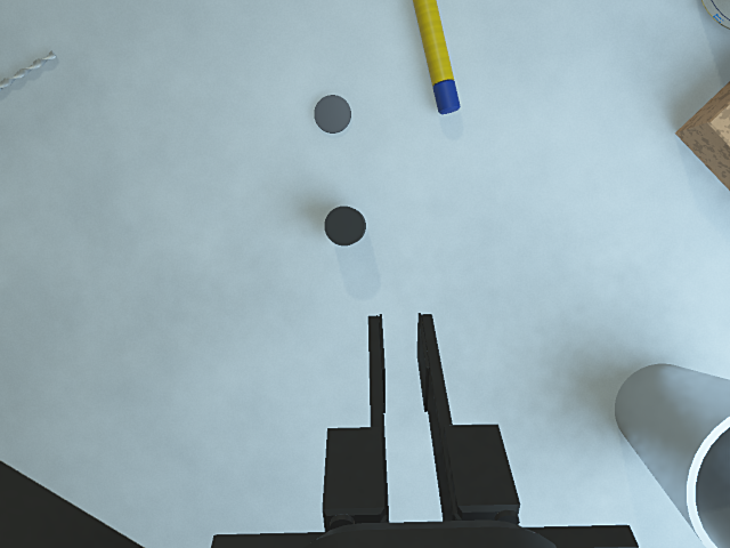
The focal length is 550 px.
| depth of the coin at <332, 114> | 11.1 in |
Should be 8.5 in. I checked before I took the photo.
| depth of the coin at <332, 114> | 8.5 in |
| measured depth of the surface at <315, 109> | 8.5 in |
